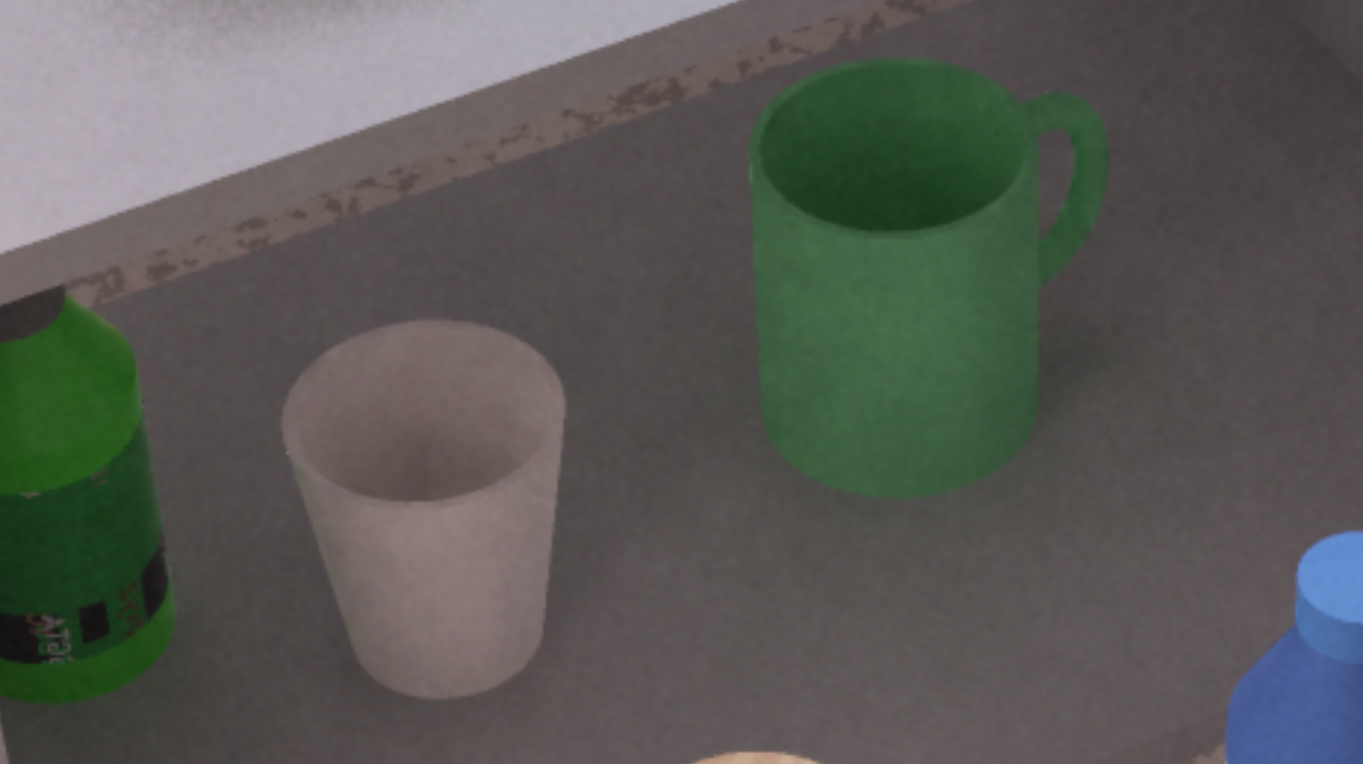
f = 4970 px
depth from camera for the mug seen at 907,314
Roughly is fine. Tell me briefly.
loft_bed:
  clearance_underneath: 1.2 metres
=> Depth: 1.3 metres.
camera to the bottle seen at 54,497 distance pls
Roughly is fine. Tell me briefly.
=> 1.3 metres from the camera.
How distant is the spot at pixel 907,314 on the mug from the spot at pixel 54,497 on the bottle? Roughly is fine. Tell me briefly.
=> approx 0.2 metres
